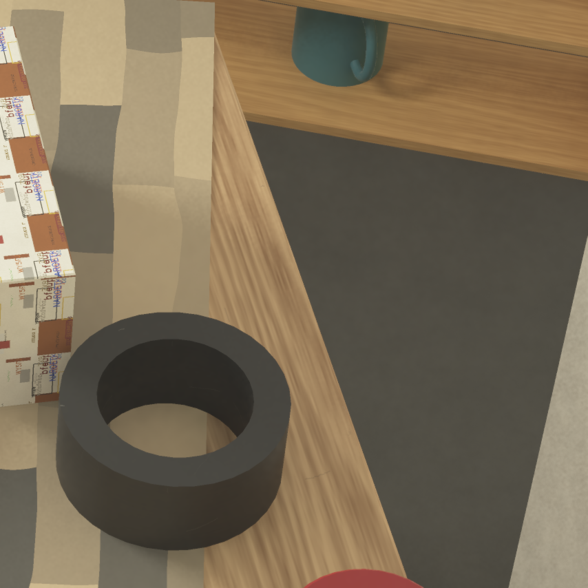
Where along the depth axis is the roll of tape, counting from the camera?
154 cm
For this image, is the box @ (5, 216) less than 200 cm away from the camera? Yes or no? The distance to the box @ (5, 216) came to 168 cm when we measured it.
yes
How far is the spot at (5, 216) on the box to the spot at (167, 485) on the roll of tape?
17 cm
